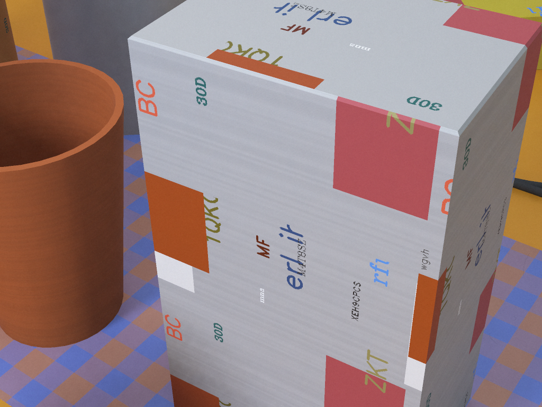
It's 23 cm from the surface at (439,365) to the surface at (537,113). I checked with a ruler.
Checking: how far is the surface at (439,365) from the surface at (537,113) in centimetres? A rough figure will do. 23 cm
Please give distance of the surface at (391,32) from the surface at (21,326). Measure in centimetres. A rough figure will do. 17 cm
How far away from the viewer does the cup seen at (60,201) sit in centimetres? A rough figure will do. 25 cm
